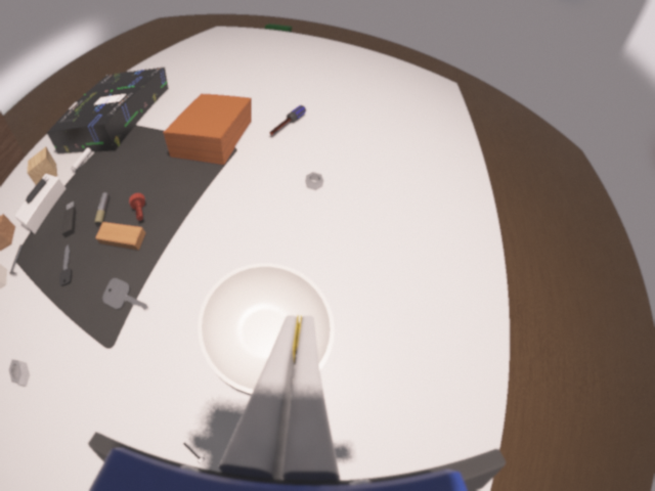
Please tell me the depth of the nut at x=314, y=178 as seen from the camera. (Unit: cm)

The depth is 30.9 centimeters.

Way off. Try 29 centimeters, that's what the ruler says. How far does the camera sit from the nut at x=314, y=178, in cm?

29 centimeters from the camera.

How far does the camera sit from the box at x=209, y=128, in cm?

25.4 centimeters from the camera.

